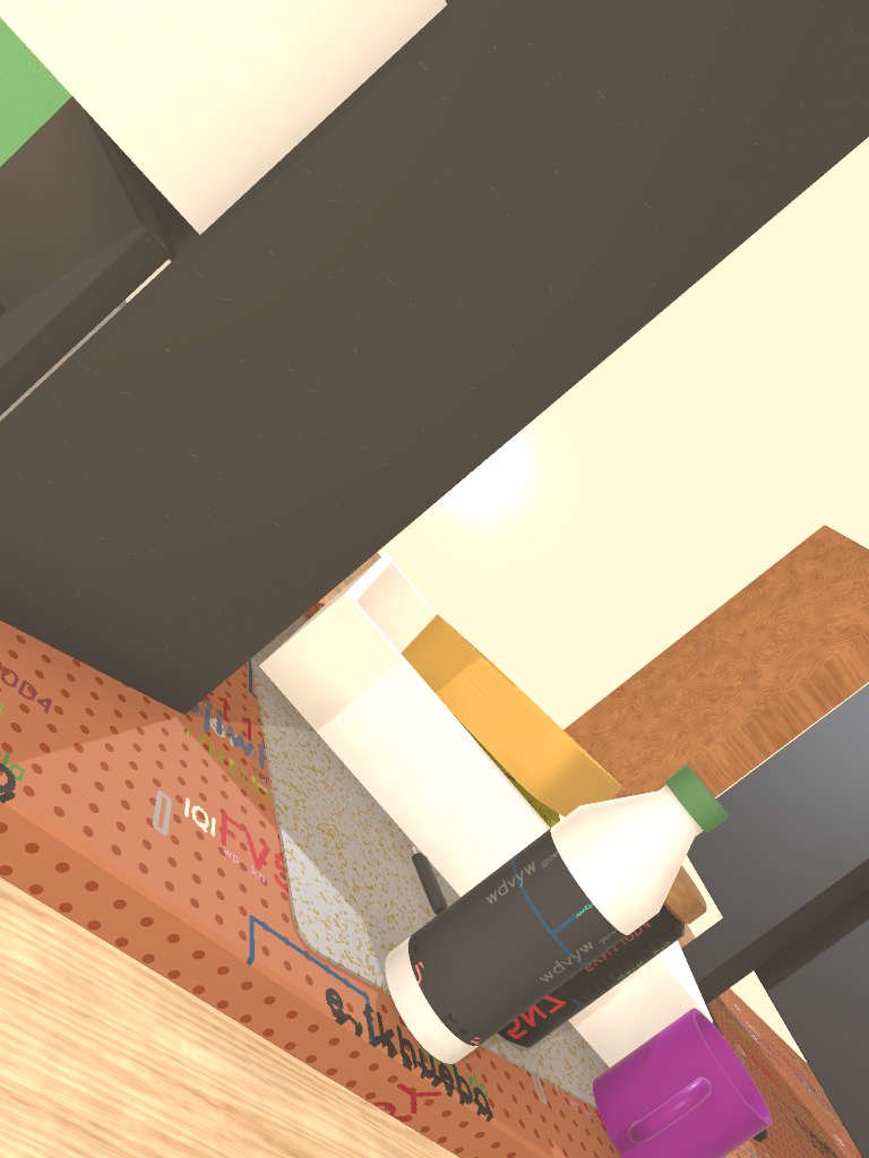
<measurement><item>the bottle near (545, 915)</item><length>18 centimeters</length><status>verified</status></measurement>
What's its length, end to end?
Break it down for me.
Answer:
Physical size = 18.0 cm (your figure)
No estimate is needed, so the answer is 18.0 cm.
